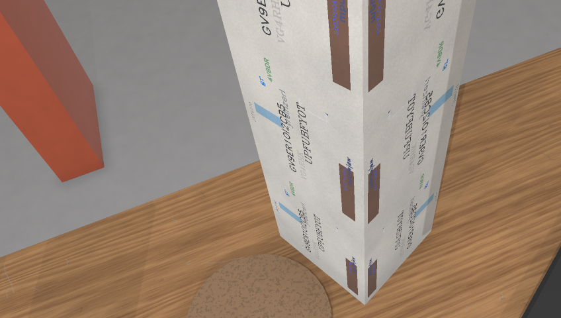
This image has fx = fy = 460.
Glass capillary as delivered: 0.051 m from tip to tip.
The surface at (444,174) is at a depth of 0.322 m.
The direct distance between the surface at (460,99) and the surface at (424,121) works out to 0.193 m.
